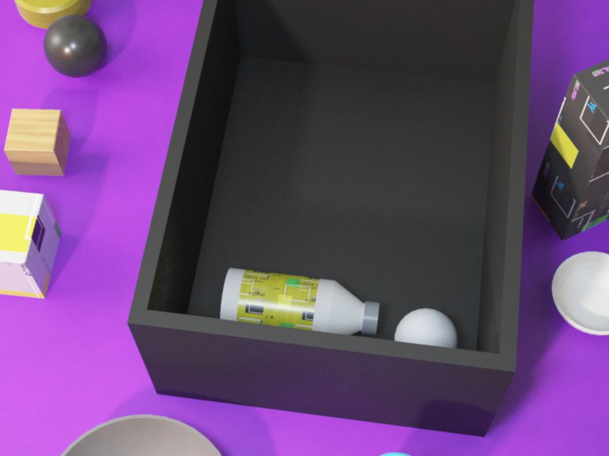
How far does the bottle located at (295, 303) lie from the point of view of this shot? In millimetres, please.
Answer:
941mm
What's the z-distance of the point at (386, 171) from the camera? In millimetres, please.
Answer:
1072mm
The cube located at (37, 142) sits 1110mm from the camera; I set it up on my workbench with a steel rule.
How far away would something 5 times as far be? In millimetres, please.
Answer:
5550mm
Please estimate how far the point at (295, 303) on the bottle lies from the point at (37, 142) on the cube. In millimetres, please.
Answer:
334mm
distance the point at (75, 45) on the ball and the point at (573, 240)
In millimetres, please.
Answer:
576mm
